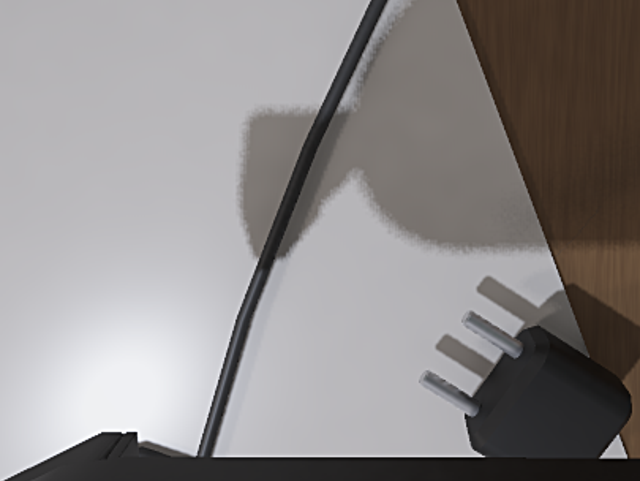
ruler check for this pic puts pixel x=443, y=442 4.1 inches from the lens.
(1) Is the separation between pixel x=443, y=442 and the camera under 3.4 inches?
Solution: No
